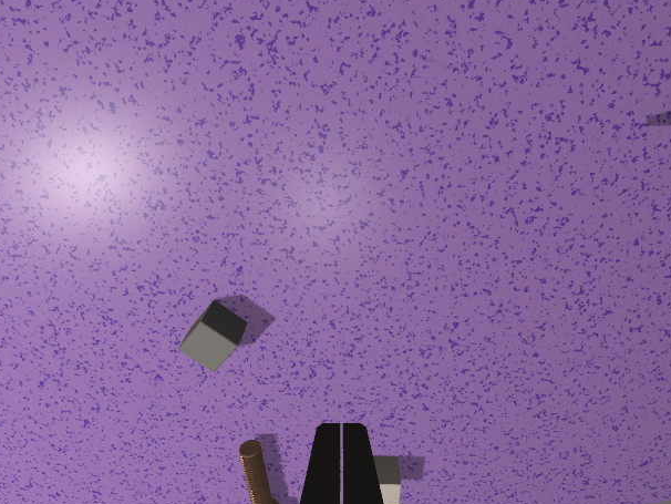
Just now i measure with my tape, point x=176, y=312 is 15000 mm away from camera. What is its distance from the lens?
Roughly 351 mm. The 15000 mm figure must have the wrong number or unit.
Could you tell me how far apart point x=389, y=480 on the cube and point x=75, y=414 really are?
about 292 mm
